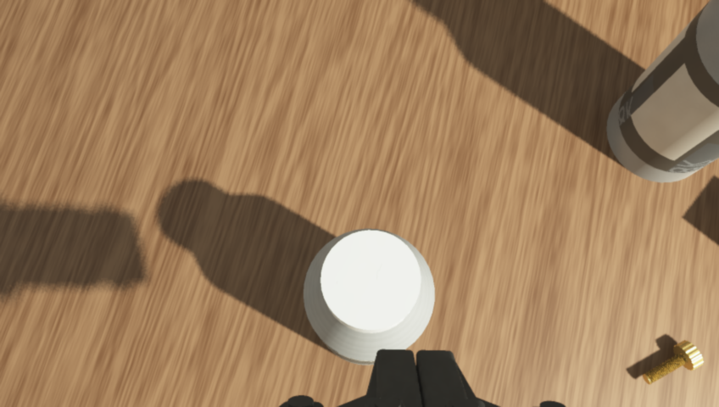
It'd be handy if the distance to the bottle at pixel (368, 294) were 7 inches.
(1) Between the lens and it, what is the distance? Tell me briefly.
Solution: Close to 7.7 inches.
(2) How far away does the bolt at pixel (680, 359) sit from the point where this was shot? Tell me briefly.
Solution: Roughly 11.1 inches from the viewpoint.
